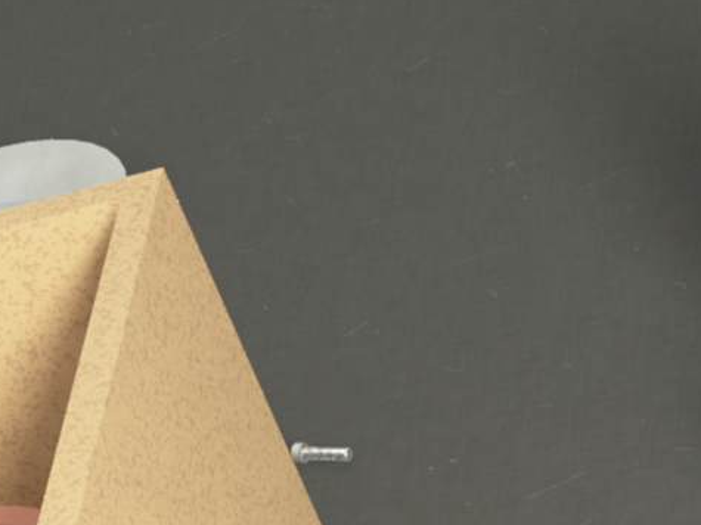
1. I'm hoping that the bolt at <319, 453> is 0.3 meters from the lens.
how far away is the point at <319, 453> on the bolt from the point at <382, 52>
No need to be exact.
Roughly 0.3 meters
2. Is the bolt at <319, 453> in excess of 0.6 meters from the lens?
Yes
